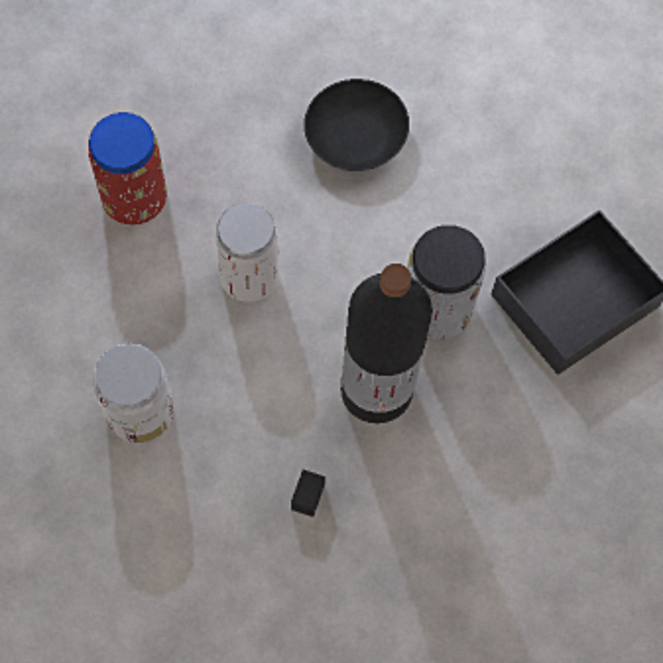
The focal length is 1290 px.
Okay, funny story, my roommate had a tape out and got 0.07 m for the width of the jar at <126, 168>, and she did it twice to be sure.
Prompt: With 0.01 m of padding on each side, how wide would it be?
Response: Going by the figure you gave, it's 0.09 m.

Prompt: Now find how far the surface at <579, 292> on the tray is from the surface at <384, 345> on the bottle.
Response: It comes to 0.33 m.

